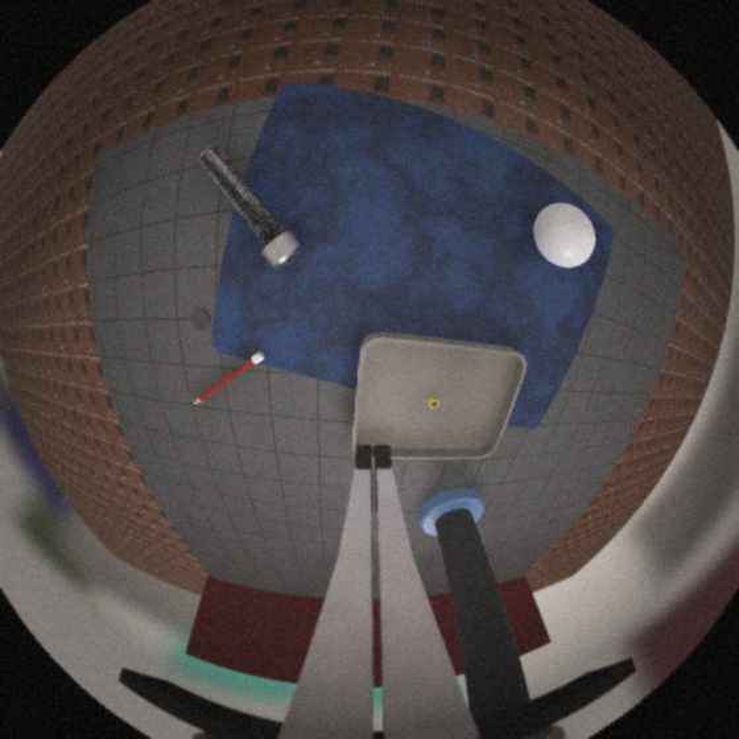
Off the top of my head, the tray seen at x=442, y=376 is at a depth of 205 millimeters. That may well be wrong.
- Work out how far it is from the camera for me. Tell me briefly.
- I'd say 240 millimeters.
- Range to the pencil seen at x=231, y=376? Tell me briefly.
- Looks like 228 millimeters.
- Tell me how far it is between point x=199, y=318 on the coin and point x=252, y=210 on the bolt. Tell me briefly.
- 112 millimeters
